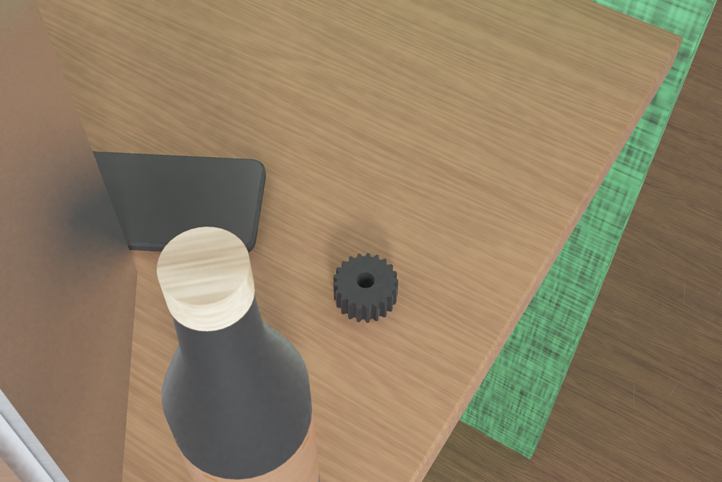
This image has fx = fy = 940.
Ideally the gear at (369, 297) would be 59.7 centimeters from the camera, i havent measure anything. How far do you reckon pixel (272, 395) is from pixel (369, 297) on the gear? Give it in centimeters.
Approx. 19.5 centimeters
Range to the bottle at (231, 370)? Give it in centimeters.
Approx. 33.6 centimeters
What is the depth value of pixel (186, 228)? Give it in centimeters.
Approx. 58.5 centimeters
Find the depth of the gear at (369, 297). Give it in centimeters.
Approx. 54.7 centimeters
